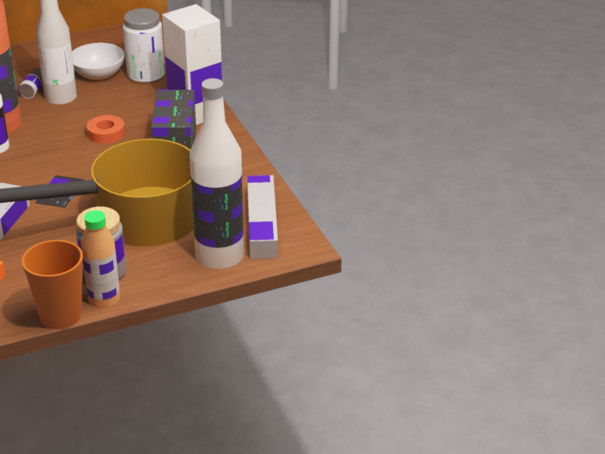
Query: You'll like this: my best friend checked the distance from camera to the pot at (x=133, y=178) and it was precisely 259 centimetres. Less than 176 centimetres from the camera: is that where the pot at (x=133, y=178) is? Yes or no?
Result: no
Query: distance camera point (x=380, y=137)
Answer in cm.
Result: 444 centimetres
